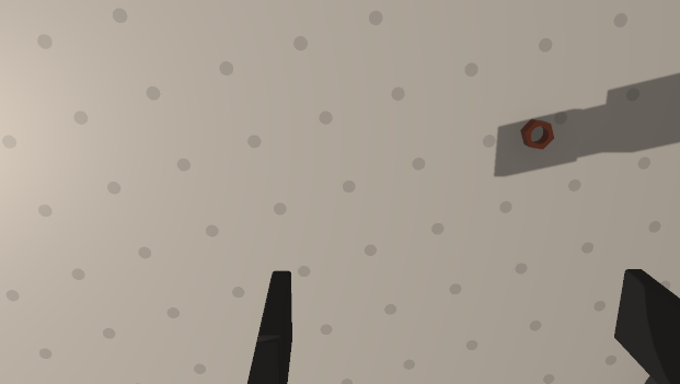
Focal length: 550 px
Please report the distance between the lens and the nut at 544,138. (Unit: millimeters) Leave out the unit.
263
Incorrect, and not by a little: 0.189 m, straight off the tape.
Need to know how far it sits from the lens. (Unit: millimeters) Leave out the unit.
189
